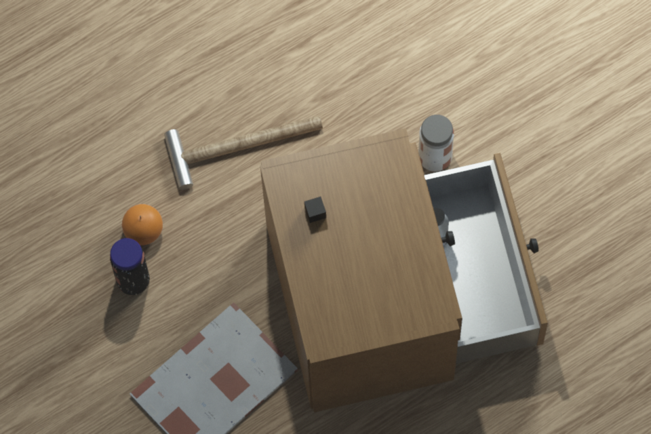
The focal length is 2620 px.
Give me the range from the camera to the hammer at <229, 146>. 478 cm.
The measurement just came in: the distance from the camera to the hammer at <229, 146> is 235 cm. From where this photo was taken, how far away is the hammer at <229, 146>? 235 cm.
